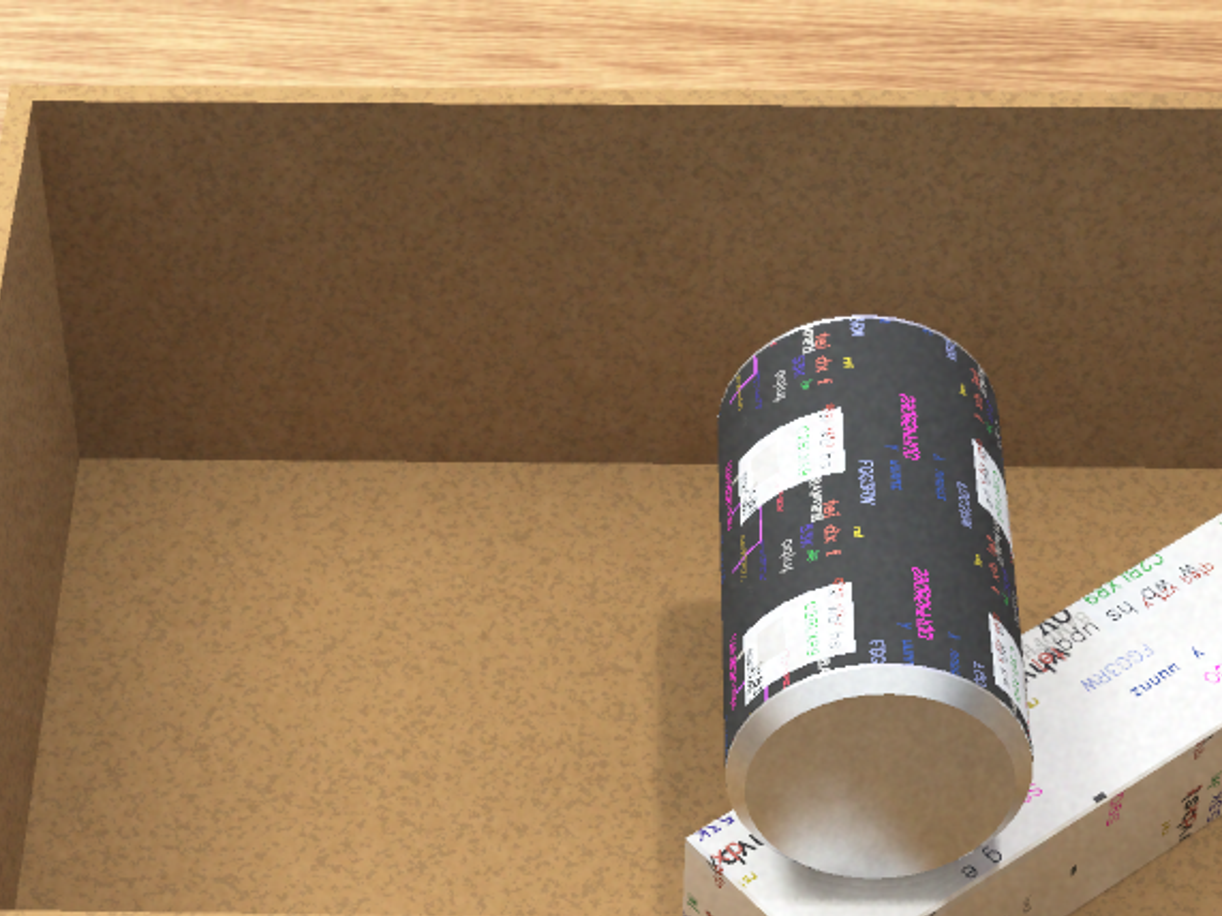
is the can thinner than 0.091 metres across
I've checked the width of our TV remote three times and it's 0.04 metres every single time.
Yes.
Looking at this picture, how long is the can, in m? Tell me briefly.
0.132 metres or so.
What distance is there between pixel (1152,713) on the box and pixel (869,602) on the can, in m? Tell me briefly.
Roughly 0.1 metres.
